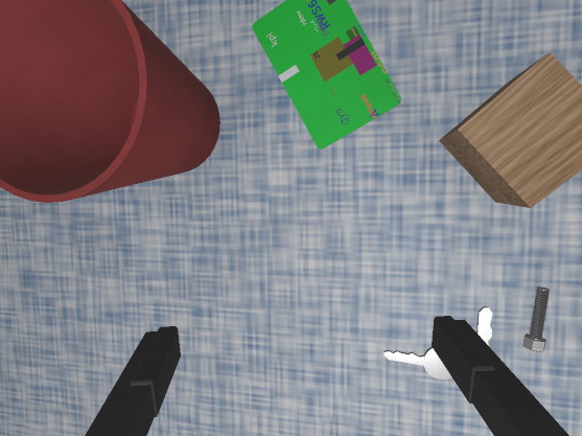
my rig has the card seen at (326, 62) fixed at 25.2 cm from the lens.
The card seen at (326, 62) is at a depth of 25.2 cm.
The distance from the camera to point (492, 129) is 18.8 cm.
